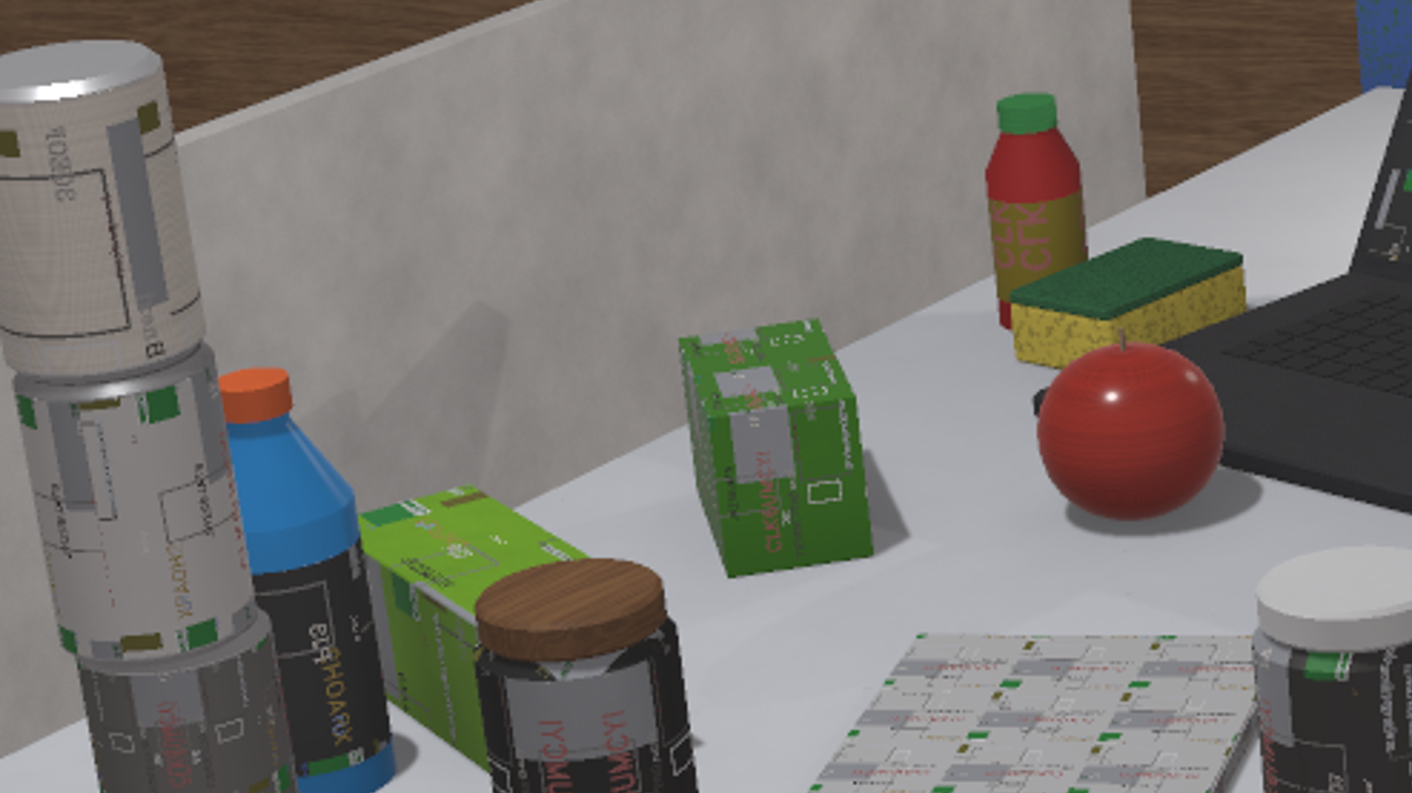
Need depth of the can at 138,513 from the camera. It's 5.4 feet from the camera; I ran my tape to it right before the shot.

Based on your figure, 5.4 feet.

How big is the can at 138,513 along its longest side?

0.4 feet.

